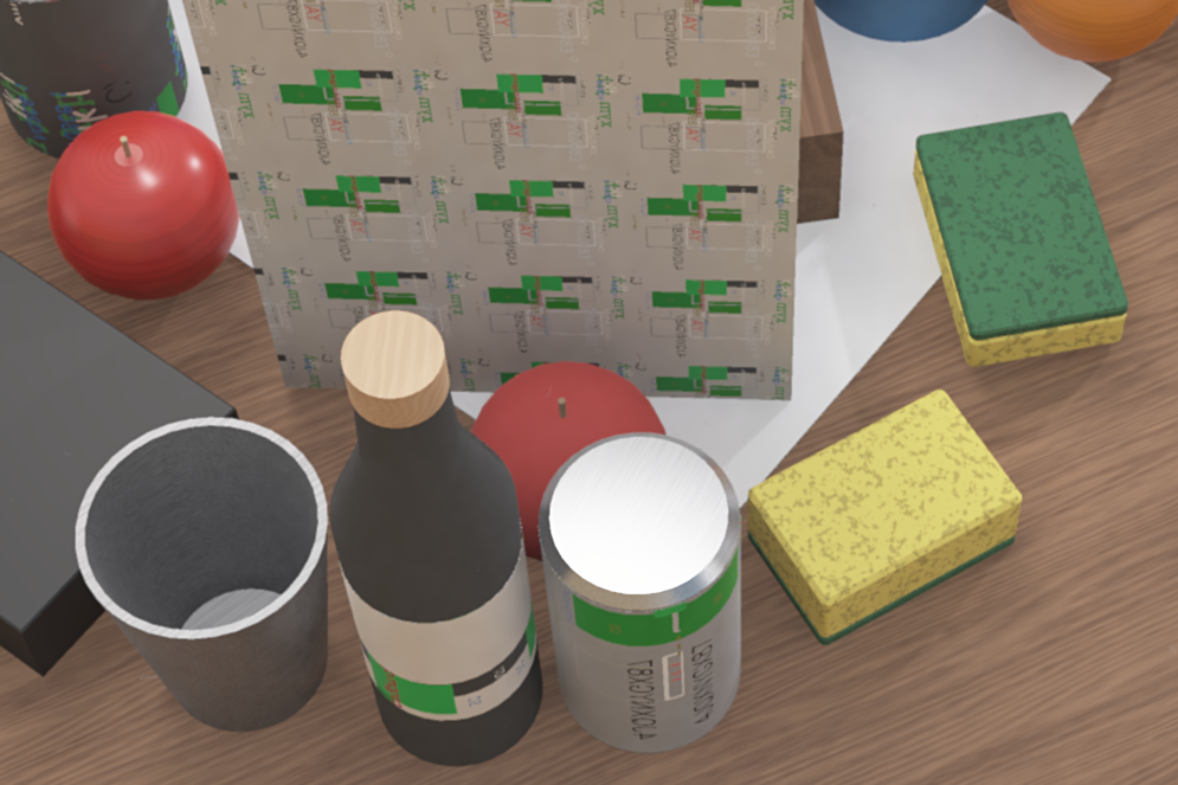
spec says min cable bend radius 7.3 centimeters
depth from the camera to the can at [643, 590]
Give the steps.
True span ≈ 6.4 cm
Edges: (547, 593), (740, 593)
Span in pixels = 740 − 547 = 193 px
Focal length ≈ 2850 px
Distance = focal length × true span ÷ span in pixels = 2850 × 6.4 ÷ 193 = 94.5 cm
